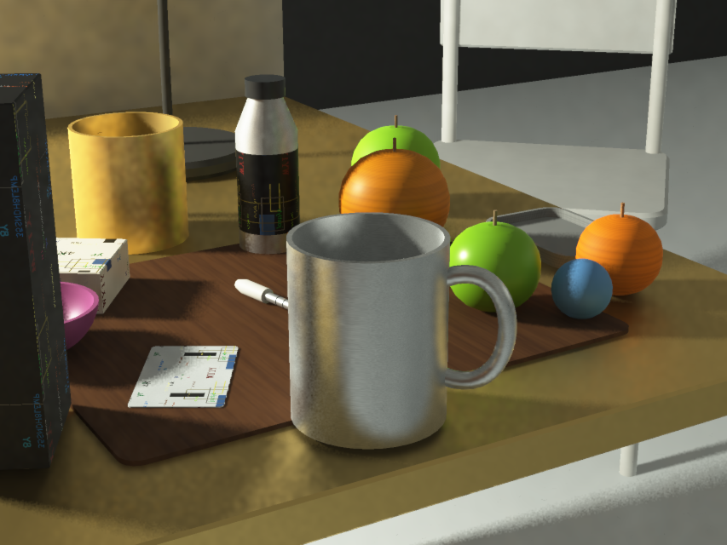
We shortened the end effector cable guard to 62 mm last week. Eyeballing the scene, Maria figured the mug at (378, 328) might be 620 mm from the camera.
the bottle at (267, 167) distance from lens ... 921 mm.
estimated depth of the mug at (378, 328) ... 625 mm.
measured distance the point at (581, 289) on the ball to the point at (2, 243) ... 374 mm.
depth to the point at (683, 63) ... 5656 mm.
